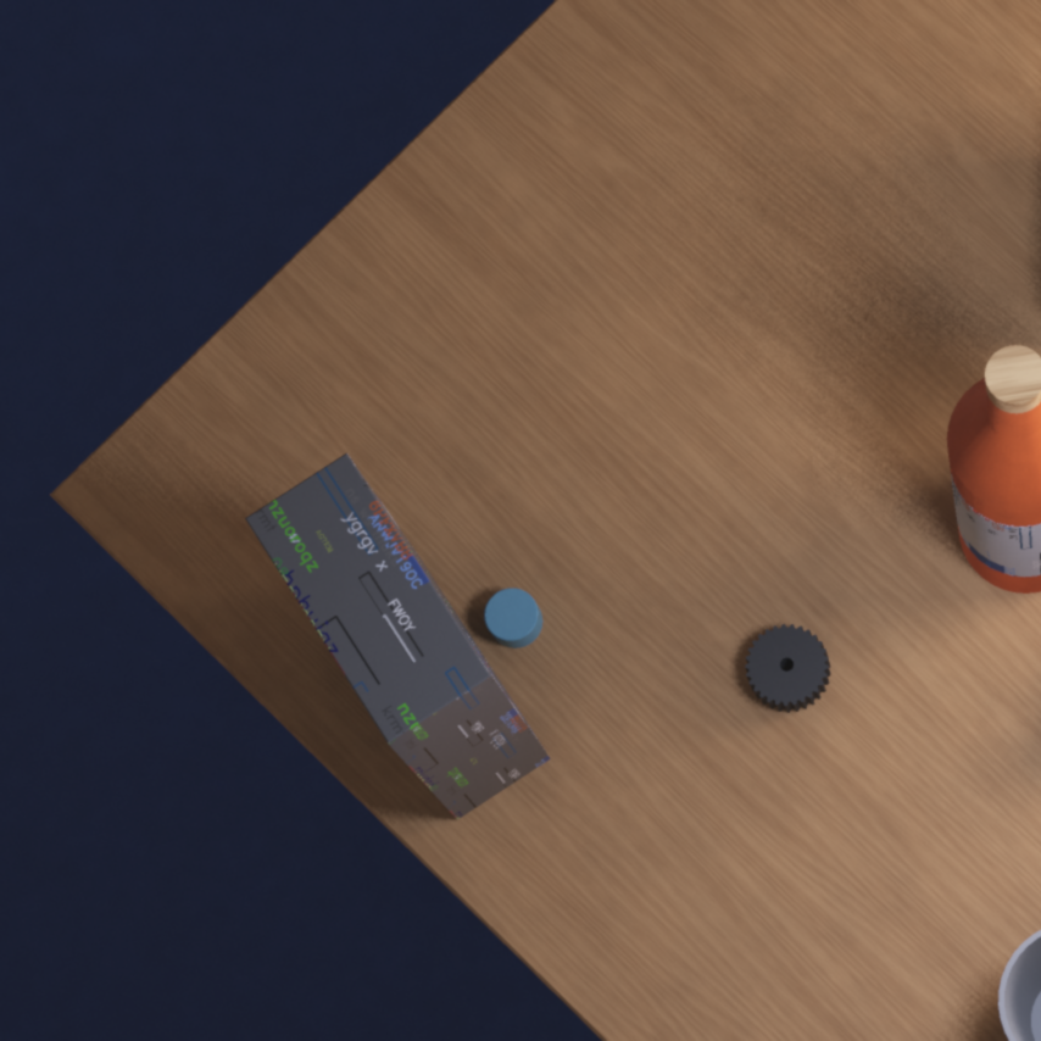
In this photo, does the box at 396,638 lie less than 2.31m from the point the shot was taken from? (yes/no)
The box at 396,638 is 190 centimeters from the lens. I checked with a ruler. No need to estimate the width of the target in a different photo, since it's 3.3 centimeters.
yes
